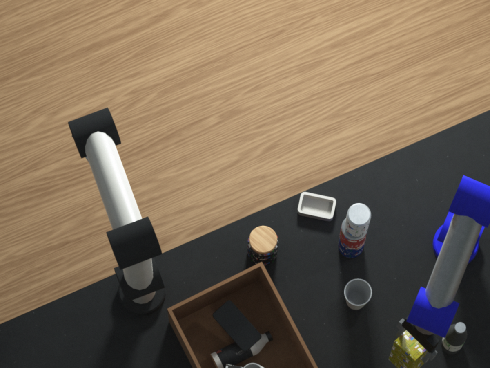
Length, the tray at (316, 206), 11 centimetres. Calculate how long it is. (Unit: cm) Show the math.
True size ≈ 11.0 cm (your figure)
No estimate is needed, so the answer is 11.0 cm.
